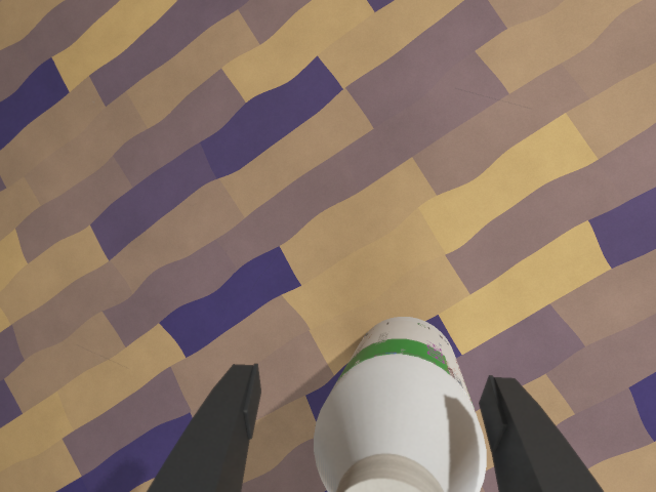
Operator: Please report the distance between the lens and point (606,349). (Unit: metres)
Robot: approx. 0.238 m
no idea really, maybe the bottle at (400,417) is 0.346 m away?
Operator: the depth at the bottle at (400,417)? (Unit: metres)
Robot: approx. 0.131 m
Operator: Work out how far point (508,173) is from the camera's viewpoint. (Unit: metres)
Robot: approx. 0.248 m
